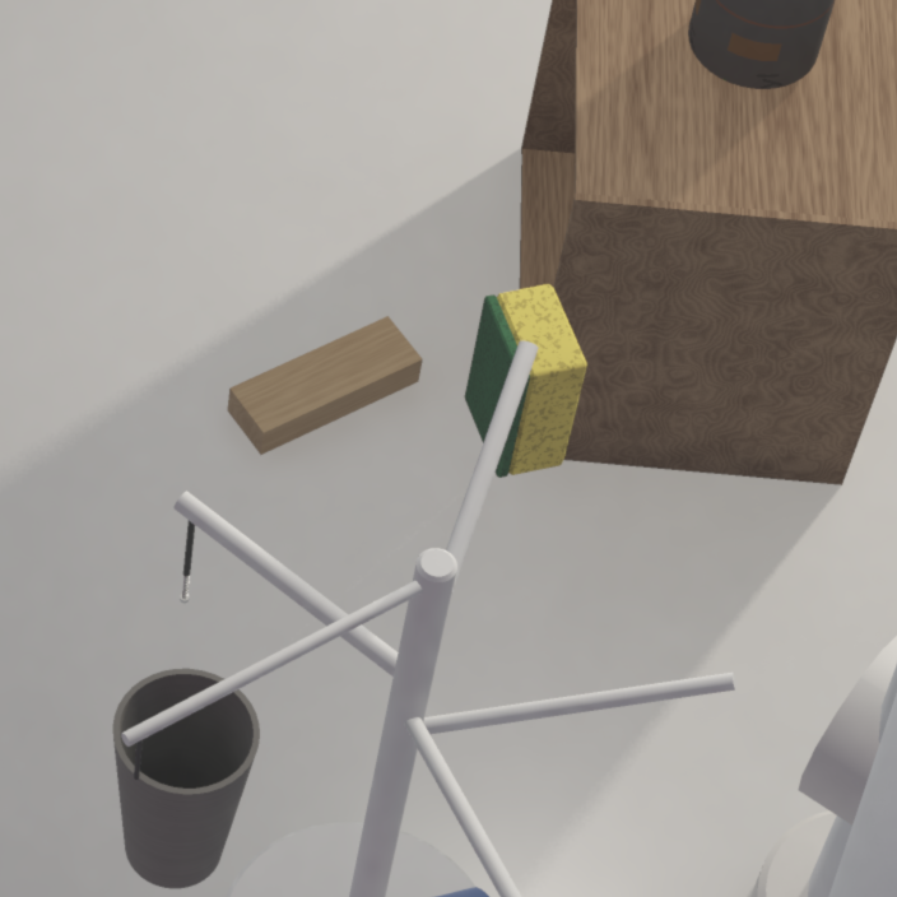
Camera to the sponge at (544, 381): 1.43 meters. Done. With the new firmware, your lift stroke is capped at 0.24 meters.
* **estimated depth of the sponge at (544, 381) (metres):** 1.43
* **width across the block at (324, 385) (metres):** 0.04
